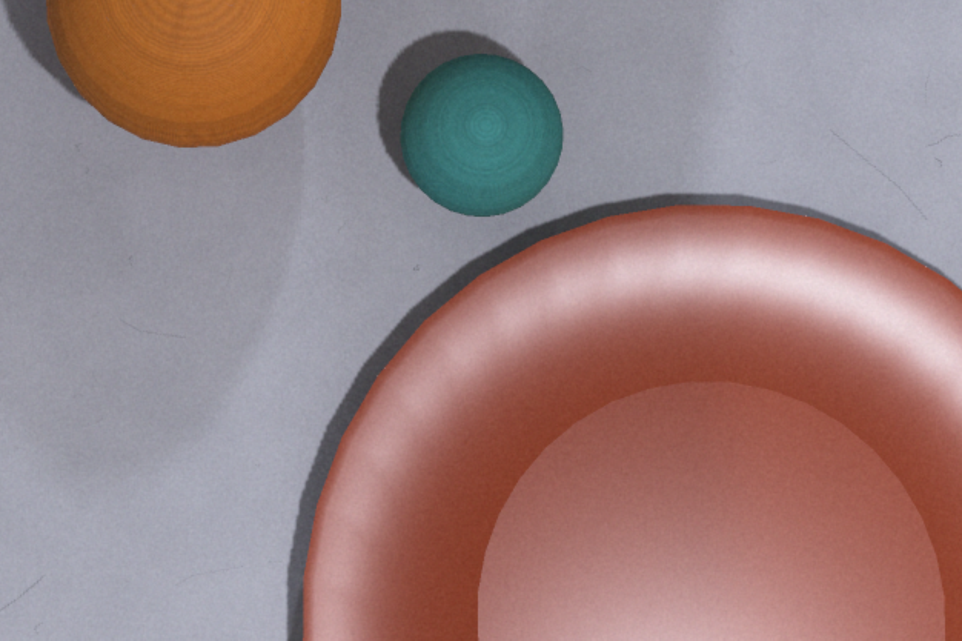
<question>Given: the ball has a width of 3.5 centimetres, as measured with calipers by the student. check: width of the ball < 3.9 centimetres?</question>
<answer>yes</answer>
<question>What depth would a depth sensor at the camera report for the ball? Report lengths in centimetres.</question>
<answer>about 73 centimetres</answer>
